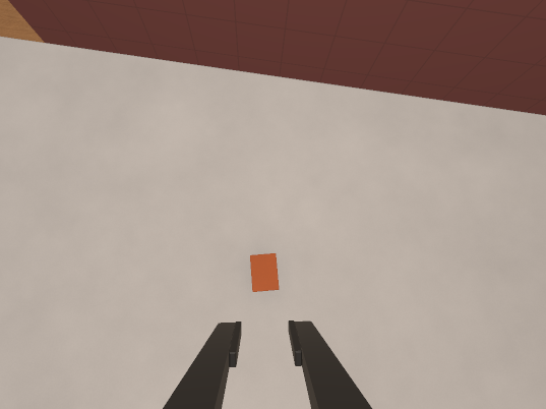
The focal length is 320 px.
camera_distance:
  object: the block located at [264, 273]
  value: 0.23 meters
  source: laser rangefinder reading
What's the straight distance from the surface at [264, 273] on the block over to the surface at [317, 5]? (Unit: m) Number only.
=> 0.238
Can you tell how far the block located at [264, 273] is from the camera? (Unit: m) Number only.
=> 0.23
